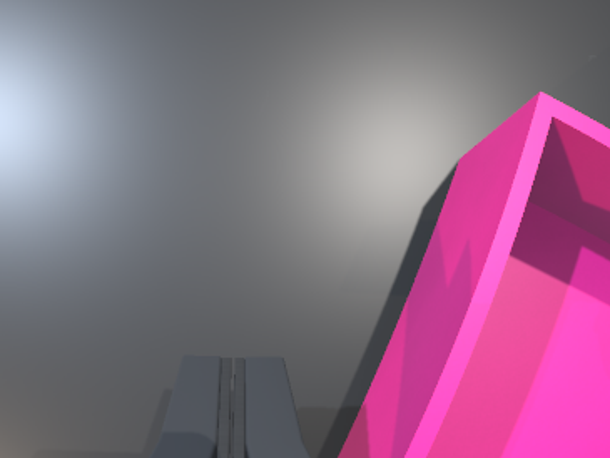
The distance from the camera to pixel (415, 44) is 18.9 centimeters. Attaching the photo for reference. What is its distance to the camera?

18.9 centimeters

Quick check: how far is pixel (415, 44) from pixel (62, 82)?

11.7 centimeters

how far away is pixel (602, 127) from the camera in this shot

12.4 centimeters

